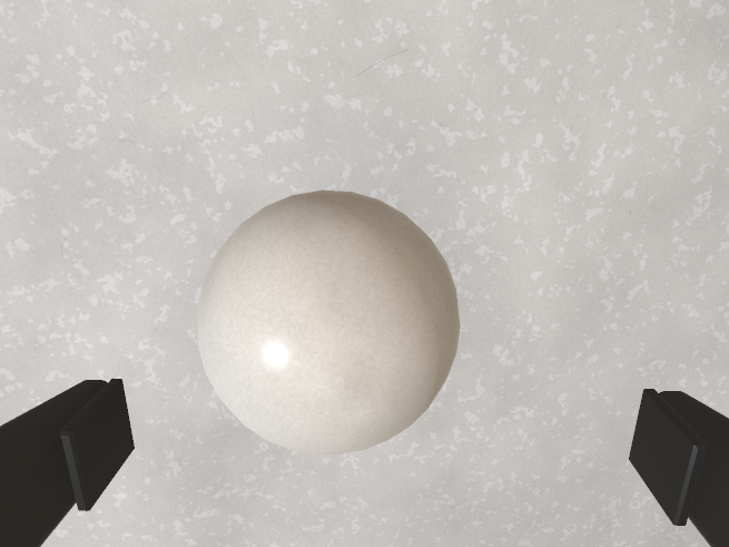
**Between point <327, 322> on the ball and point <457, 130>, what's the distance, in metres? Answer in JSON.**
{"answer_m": 0.085}

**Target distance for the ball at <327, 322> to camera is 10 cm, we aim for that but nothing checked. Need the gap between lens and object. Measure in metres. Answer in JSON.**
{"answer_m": 0.097}

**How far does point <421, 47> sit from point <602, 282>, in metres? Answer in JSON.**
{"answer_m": 0.1}

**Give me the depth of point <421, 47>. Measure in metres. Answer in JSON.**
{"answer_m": 0.144}

